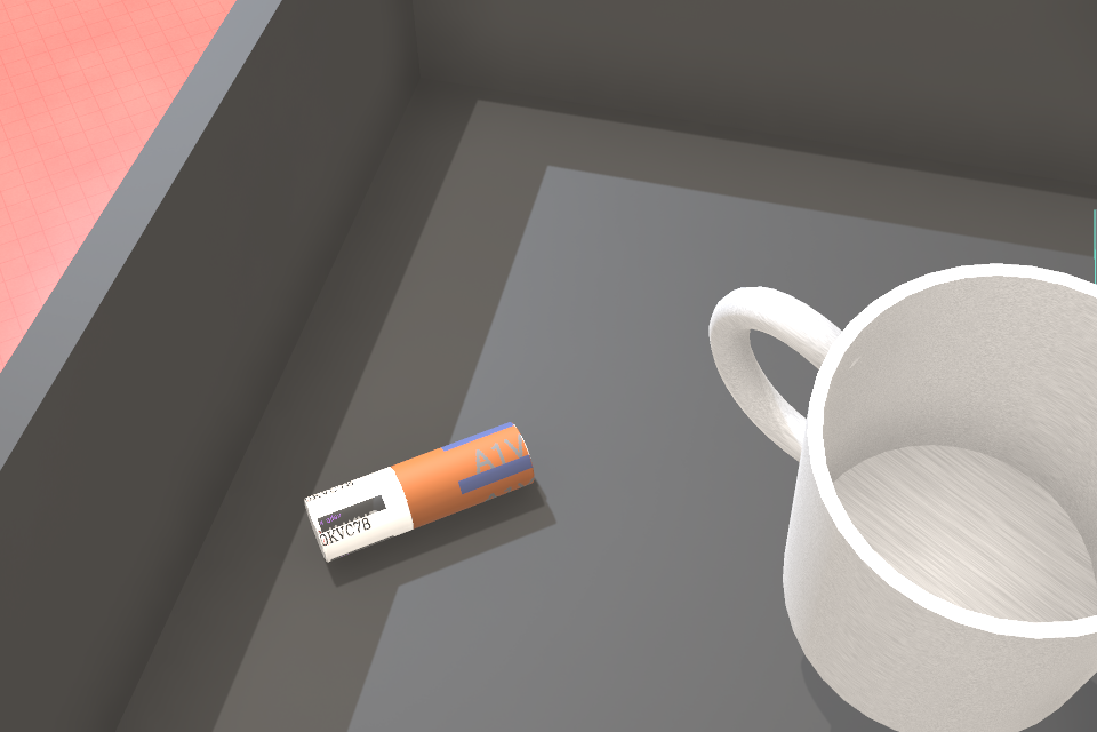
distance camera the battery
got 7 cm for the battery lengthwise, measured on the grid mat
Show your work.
Actual size = 7.0 cm (as stated)
Edges: (313, 531), (527, 450)
Size in the image = √((527 - 313)² + (531 - 450)²) = 229 px
Focal length ≈ 1310 px
Depth = focal length × actual size / size in the image = 1310 × 7.0 / 229 = 40.0 cm
